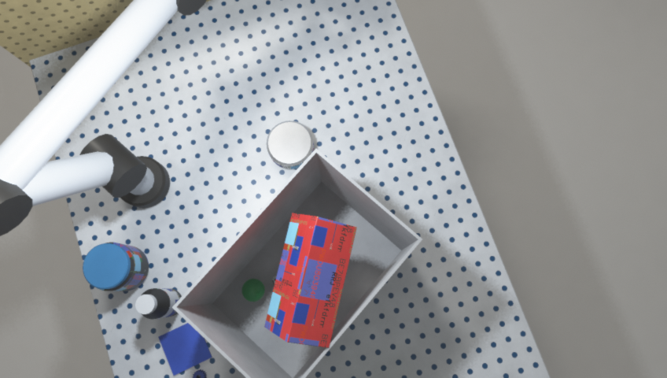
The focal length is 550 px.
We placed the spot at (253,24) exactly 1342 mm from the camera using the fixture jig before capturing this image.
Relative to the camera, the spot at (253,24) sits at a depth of 1342 mm.
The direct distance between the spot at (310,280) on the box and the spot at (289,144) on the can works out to 419 mm.
